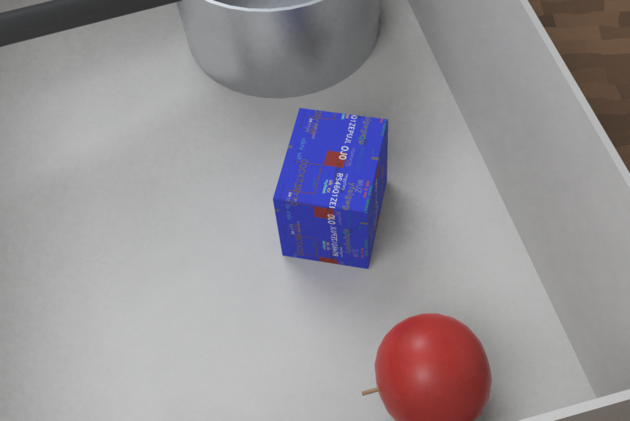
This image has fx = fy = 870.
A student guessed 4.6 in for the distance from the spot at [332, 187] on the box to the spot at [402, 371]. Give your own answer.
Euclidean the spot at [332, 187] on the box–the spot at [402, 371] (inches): 5.1
